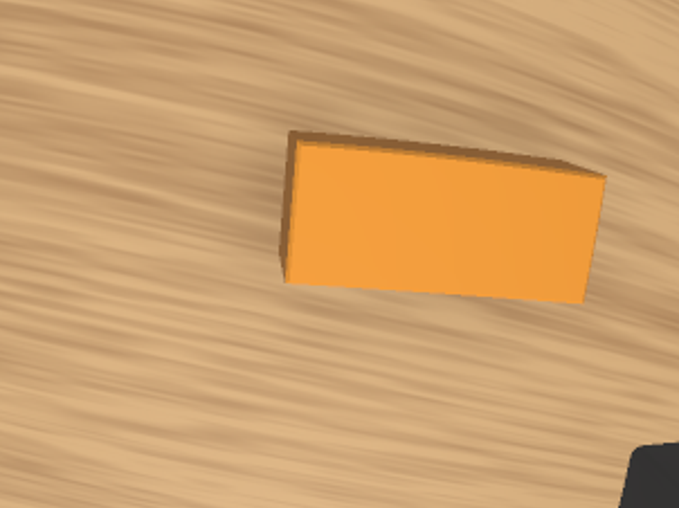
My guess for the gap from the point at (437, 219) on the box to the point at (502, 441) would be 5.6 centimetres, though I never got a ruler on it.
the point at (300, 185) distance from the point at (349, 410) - 6.8 centimetres
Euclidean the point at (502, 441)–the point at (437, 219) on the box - 7.7 centimetres
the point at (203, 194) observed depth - 16.6 centimetres
